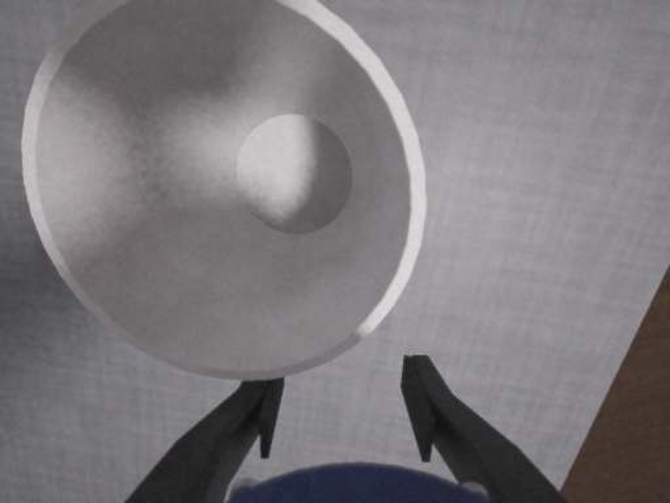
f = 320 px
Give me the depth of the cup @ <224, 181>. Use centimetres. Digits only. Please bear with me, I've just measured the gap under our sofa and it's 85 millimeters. 15.1
